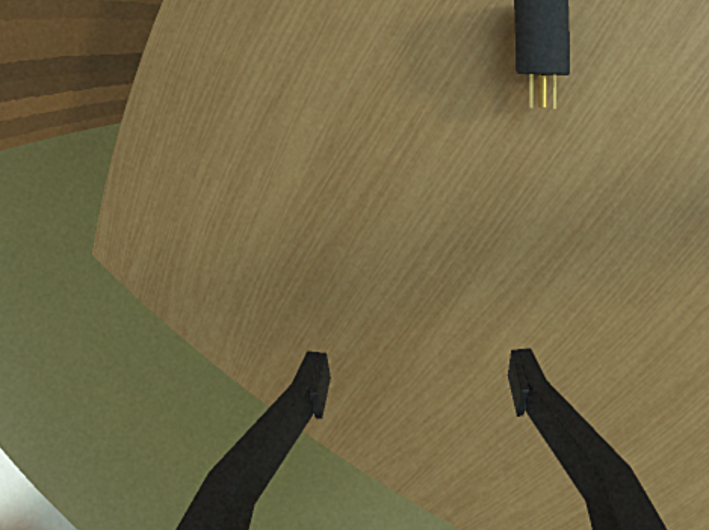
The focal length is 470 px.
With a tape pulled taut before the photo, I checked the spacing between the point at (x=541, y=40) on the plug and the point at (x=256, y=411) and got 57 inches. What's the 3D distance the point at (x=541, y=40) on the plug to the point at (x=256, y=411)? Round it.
The 3D distance between the point at (x=541, y=40) on the plug and the point at (x=256, y=411) comes to 57 inches.
